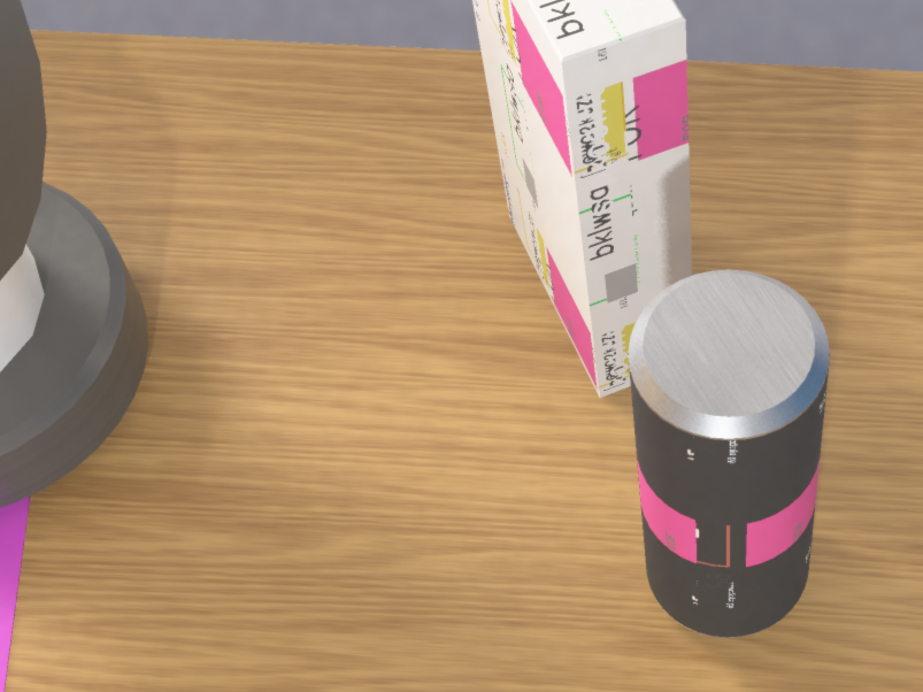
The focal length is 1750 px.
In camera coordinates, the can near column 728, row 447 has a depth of 0.452 m.
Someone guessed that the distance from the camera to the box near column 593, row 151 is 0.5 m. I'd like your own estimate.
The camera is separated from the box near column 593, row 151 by 0.496 m.
